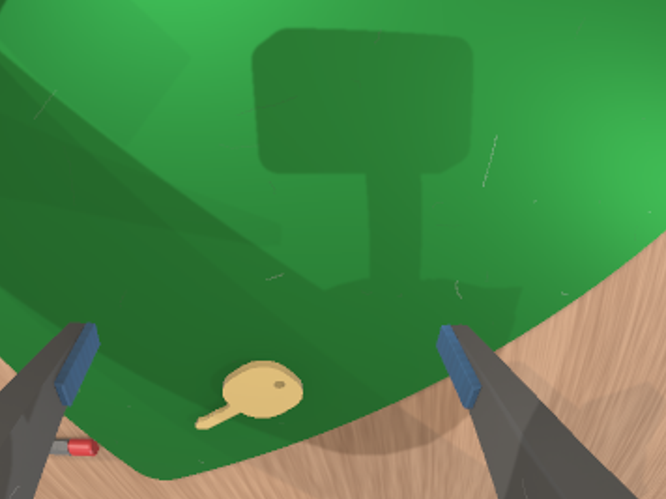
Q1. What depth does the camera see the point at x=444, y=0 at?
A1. The point at x=444, y=0 sits about 9.9 centimeters away.

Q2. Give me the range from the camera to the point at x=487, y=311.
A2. The camera is 15.3 centimeters from the point at x=487, y=311.

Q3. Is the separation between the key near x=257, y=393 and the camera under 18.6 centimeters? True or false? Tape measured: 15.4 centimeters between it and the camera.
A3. true

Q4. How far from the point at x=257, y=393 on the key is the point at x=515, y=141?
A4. It comes to 11.8 centimeters.

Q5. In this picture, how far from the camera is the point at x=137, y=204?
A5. Depth: 11.6 centimeters.

